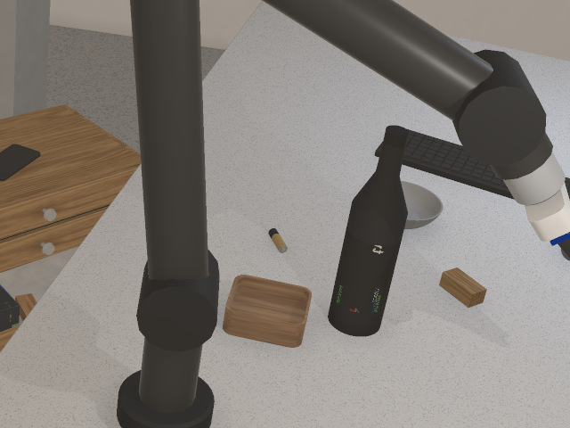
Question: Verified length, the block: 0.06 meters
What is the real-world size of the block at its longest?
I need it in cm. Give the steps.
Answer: Physical span ≈ 6.0 cm (your figure)
So the length is 6.0 cm.
